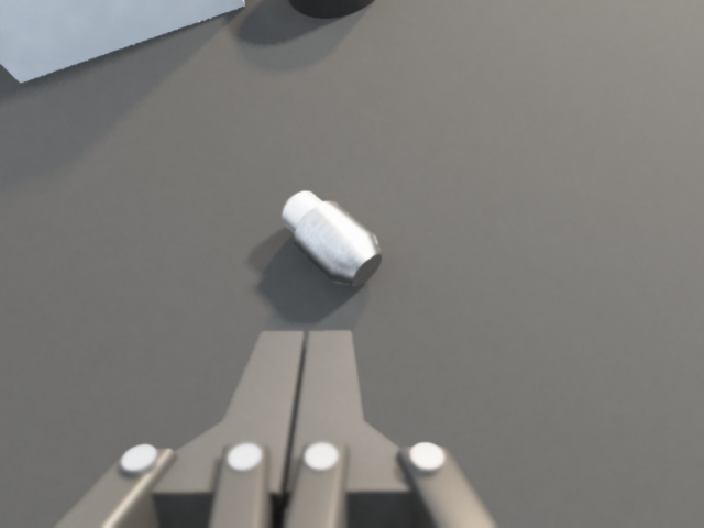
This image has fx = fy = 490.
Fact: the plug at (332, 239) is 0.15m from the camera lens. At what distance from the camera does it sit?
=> 0.15m
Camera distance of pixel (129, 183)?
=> approx. 0.199m
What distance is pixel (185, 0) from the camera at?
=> approx. 0.221m
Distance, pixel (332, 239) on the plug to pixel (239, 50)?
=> approx. 0.121m
